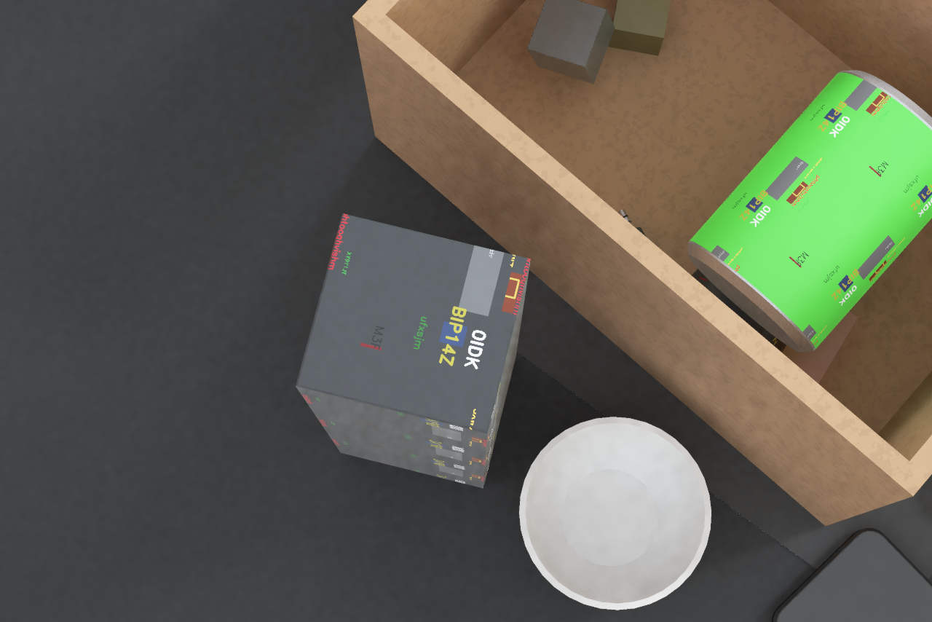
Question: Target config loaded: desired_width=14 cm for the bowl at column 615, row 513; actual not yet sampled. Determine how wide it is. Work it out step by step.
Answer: Depth ≈ 80.6 cm
Edge pixels: (547, 445), (683, 581)
Size in pixels = √((683 - 547)² + (581 - 445)²) = 192 px
Focal length ≈ 1700 px
Real size = depth · size in pixels / focal length = 80.6 · 192 / 1700 = 9.1 cm
